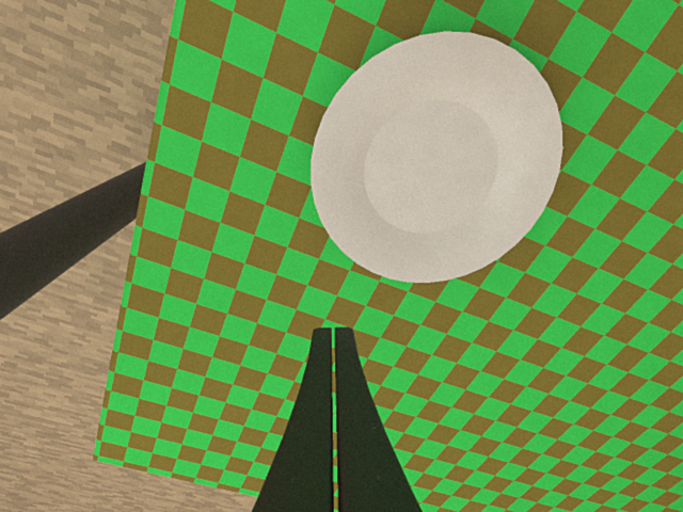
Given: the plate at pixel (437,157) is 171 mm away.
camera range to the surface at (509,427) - 264 mm.
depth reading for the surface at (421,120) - 163 mm.
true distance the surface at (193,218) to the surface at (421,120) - 122 mm.
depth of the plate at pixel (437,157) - 171 mm.
